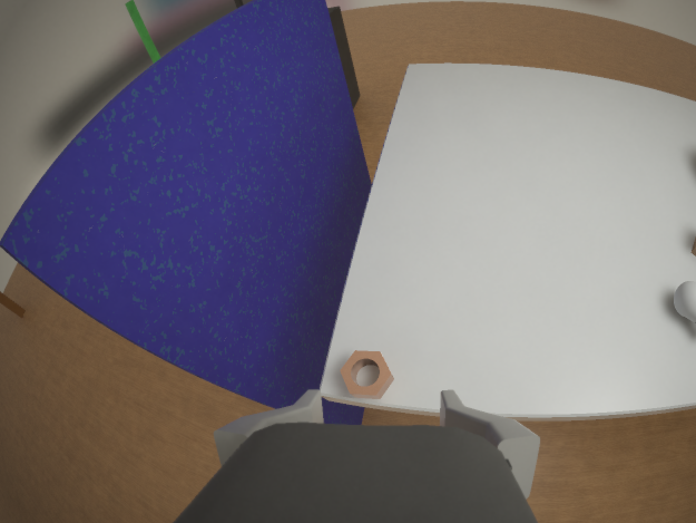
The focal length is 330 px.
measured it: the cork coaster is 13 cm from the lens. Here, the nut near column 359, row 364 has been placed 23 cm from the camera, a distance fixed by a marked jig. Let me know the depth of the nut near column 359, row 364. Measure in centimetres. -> 23
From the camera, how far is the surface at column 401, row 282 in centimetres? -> 27
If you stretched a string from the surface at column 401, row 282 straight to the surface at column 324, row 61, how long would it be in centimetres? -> 42.9
